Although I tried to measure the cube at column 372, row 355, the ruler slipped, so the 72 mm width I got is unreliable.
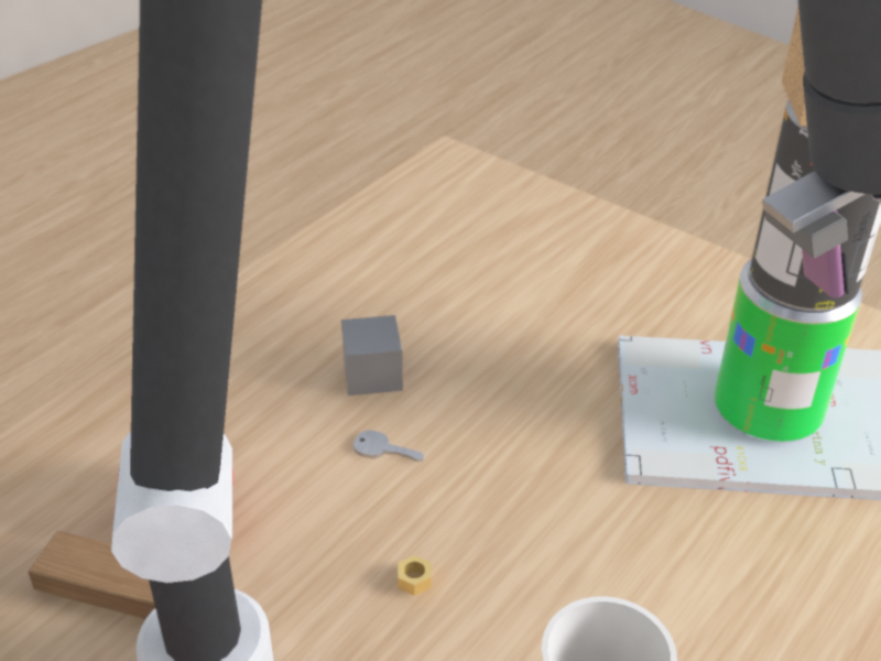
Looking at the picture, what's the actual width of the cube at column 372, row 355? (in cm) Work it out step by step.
Depth ≈ 79.4 cm
Endpoints: (344, 357), (401, 352)
Apparent size = √((401 − 344)² + (357 − 352)²) = 57 px
Focal length ≈ 1170 px
Real size = depth × apparent size / focal length = 79.4 × 57 / 1170 = 3.9 cm
